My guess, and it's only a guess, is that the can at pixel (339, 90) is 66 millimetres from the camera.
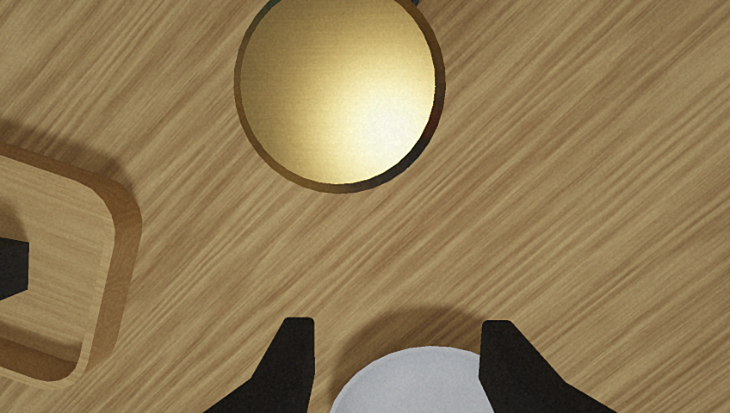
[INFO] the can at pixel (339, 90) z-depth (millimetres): 141
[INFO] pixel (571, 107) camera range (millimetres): 240
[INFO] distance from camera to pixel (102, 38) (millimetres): 255
